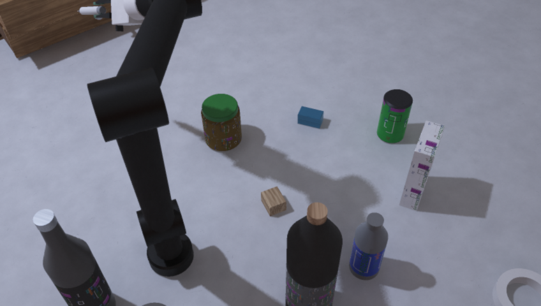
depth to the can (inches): 47.9
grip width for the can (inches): 2.5
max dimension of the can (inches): 5.1
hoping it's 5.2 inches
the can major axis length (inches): 5.1
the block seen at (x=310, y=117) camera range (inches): 51.4
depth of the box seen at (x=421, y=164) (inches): 41.5
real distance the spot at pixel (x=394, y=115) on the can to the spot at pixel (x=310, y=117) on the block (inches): 8.1
